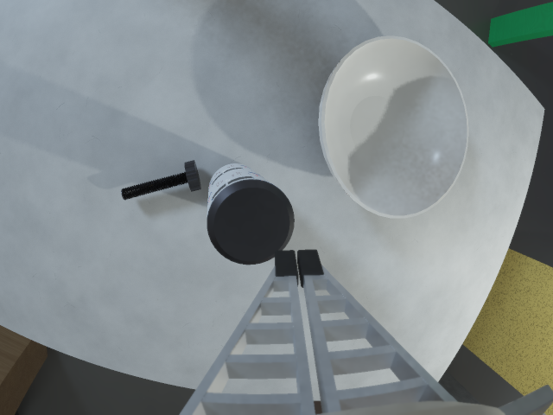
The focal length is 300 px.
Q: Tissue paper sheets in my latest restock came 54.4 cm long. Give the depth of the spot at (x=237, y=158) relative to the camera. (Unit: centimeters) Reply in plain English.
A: The camera is 29.4 cm from the spot at (x=237, y=158).
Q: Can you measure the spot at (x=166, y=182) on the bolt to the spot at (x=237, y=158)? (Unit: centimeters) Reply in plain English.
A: Looks like 7.4 cm.
